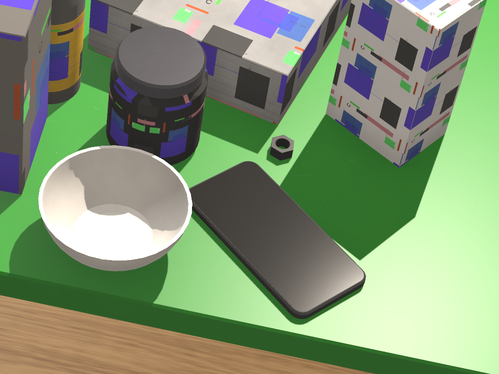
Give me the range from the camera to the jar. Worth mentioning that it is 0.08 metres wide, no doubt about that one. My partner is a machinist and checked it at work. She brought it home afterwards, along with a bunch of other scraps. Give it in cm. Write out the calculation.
Real span ≈ 8.0 cm, as given
Edge pixels: (109, 87), (204, 101)
Span in pixels = √((204 − 109)² + (101 − 87)²) = 96 px
Focal length ≈ 1540 px
Depth = focal length × real span / span in pixels = 1540 × 8.0 / 96 = 128.3 cm
